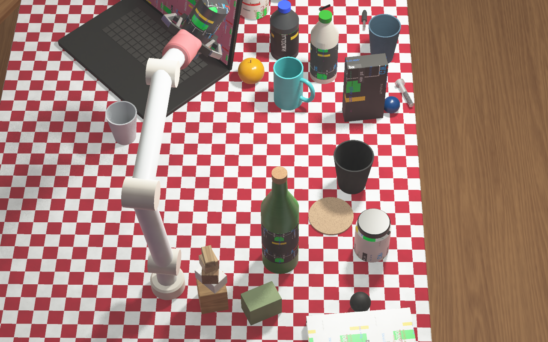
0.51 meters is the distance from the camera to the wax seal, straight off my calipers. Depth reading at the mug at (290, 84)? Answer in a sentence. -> I'd say 2.63 meters.
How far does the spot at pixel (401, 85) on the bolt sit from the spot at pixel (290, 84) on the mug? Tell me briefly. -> ~0.28 meters
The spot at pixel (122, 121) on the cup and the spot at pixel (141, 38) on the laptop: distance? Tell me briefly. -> Roughly 0.27 meters.
